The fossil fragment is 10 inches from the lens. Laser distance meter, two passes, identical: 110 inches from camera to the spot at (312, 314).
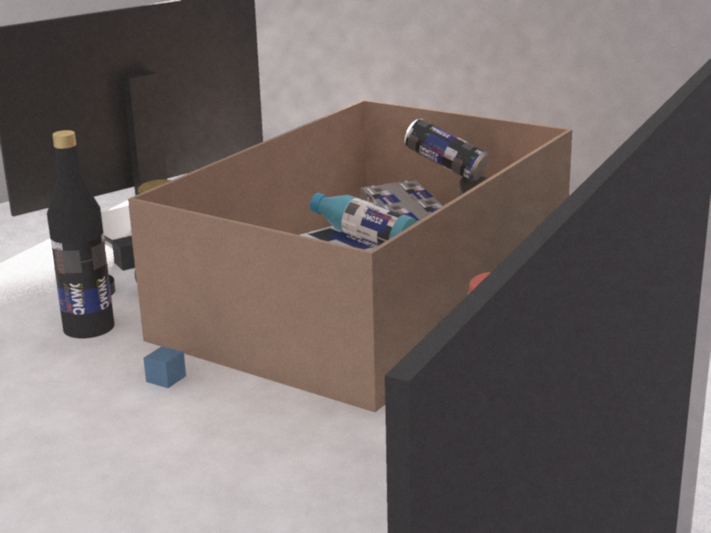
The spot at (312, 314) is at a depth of 110 inches.
